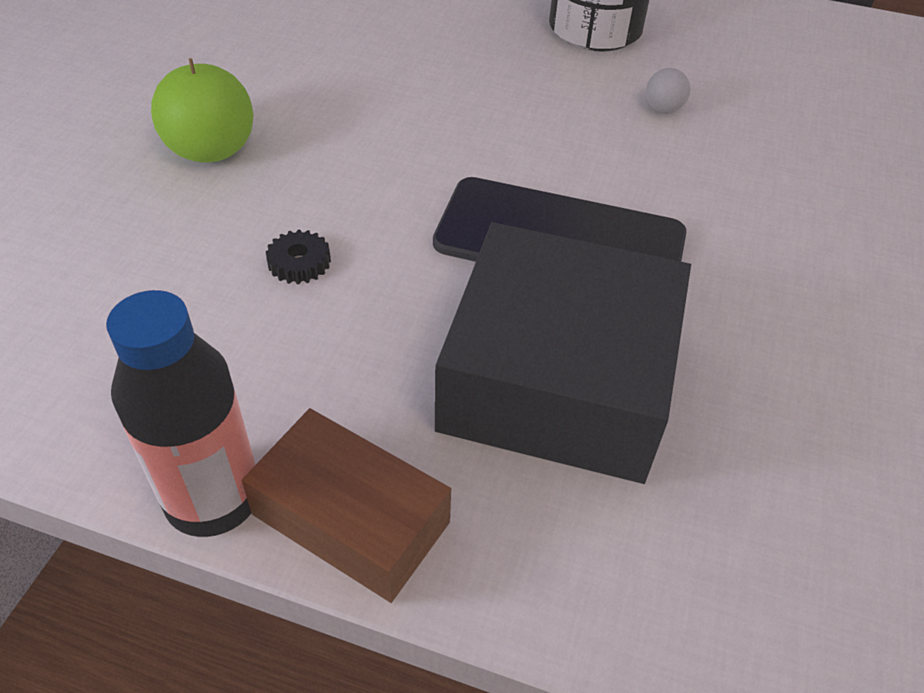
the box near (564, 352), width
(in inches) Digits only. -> 4.4
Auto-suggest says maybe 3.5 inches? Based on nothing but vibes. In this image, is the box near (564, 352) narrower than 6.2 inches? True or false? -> True.
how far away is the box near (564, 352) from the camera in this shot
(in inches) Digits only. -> 16.3
